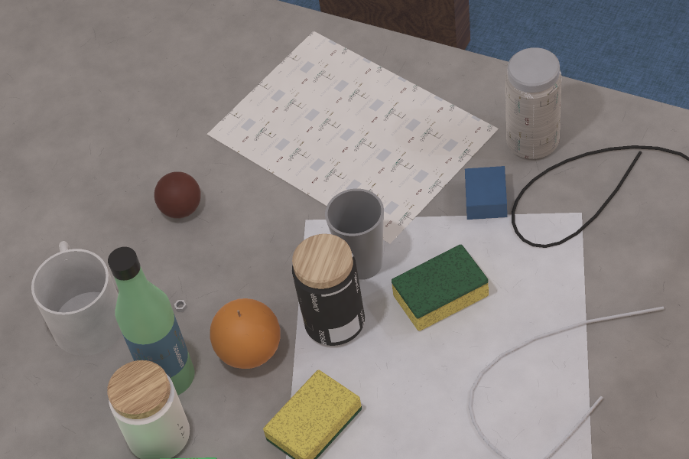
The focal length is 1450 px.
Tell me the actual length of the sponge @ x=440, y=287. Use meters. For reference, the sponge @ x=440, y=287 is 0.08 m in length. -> 0.08 m.
